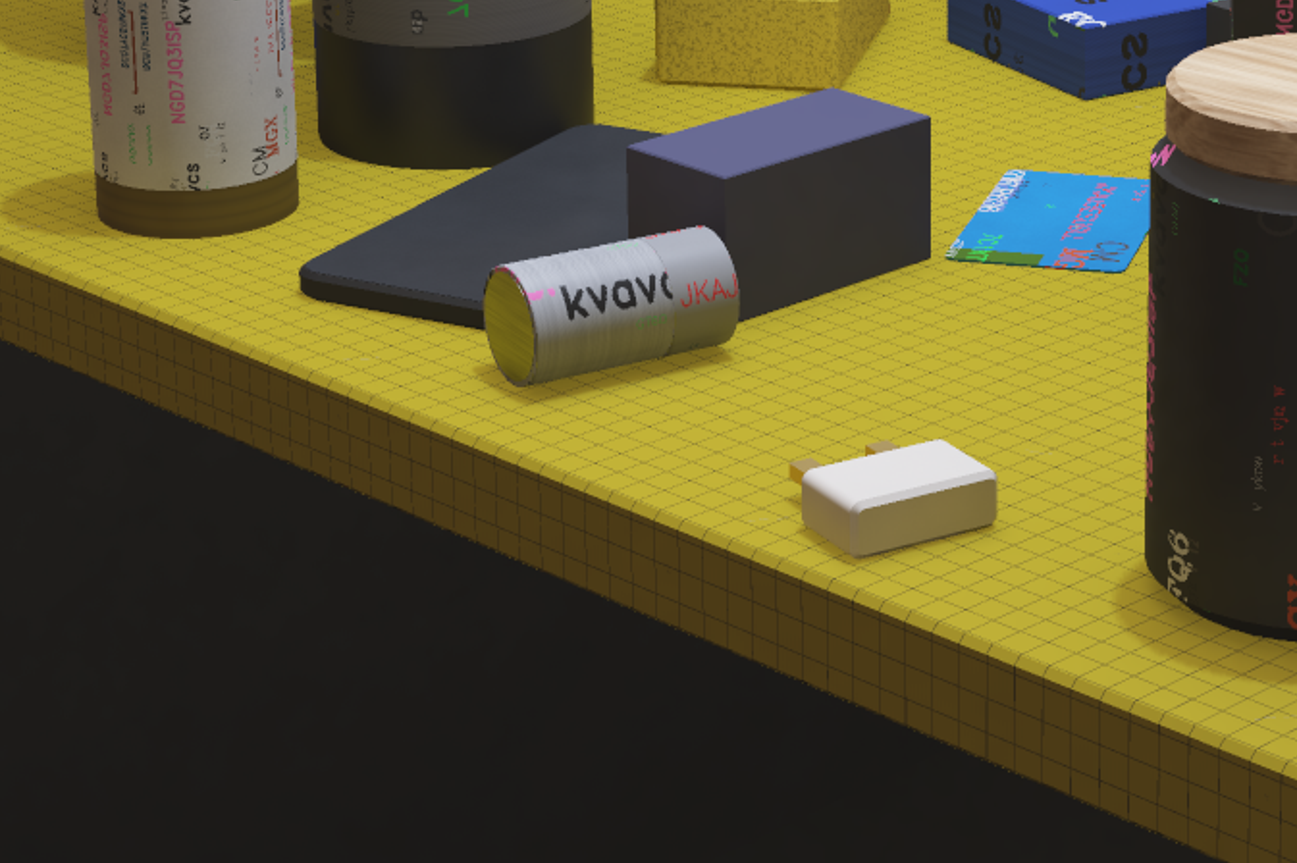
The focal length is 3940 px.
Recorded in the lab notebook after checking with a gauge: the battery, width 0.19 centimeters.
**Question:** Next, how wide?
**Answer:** I think there's been a mix-up: it looks like 3.2 centimeters, not 0.19 centimeters.

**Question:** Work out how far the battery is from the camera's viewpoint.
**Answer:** ~104.5 centimeters.

